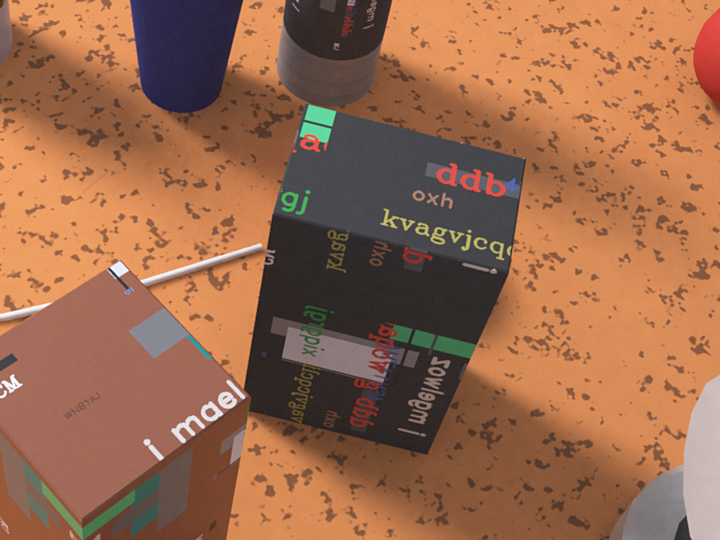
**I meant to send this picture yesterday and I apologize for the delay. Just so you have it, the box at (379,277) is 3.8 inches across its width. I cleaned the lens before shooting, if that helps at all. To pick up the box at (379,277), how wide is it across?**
3.8 inches

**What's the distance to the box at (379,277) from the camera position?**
20.7 inches

